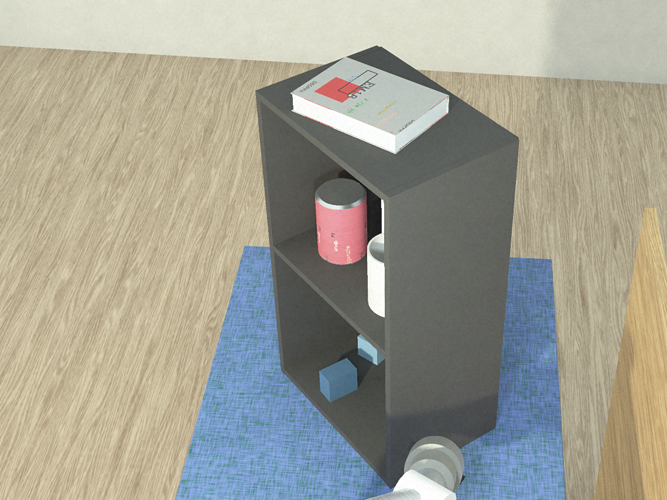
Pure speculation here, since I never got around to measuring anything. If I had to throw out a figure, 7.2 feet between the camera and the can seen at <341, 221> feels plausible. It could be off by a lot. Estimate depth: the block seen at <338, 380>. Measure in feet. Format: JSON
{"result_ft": 5.9}

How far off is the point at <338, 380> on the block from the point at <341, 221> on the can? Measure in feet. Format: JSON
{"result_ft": 1}

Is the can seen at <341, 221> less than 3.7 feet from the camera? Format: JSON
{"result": false}

